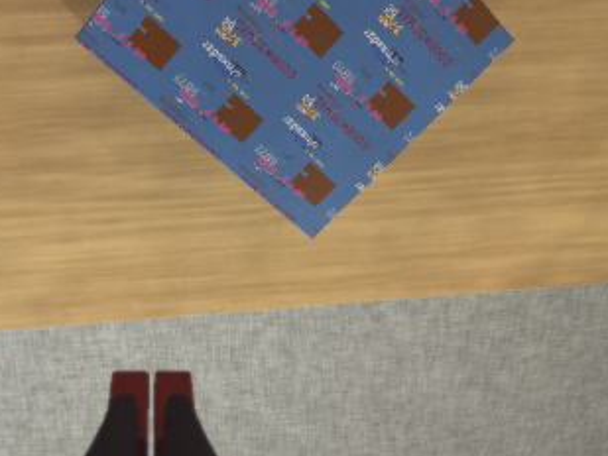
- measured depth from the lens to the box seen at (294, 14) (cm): 27
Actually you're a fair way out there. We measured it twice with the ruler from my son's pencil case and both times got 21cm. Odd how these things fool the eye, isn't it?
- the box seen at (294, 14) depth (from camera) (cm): 21
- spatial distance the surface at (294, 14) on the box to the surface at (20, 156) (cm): 16
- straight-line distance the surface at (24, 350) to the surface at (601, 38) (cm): 89
